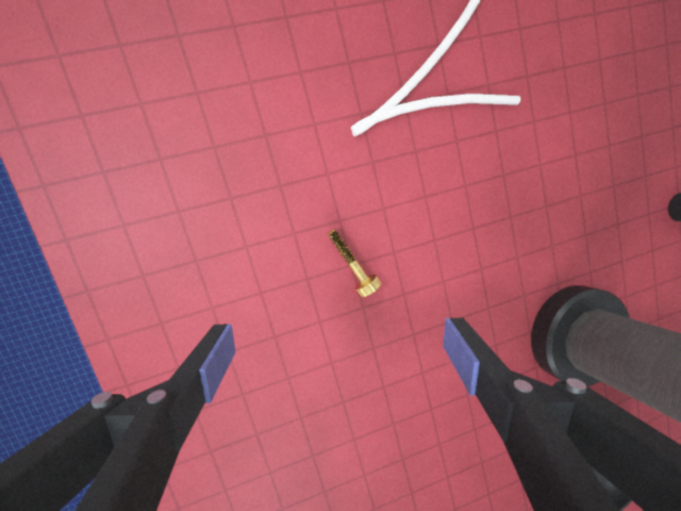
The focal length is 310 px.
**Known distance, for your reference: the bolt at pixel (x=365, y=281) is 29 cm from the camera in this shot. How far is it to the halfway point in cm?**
14.5 cm

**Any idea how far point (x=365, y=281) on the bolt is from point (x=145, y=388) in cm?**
about 21.9 cm

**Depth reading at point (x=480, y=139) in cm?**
about 31.3 cm

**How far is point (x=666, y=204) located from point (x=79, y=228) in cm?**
about 60.6 cm

